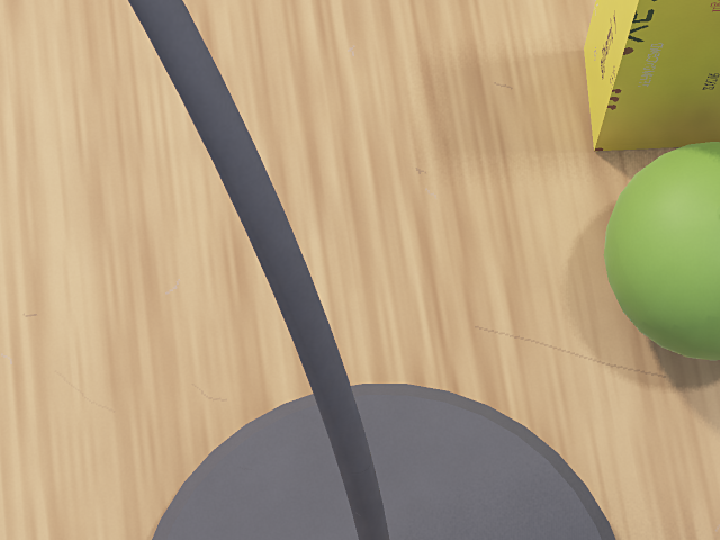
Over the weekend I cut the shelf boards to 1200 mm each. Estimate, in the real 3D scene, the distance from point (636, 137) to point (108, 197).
173 mm
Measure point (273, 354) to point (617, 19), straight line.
150 mm
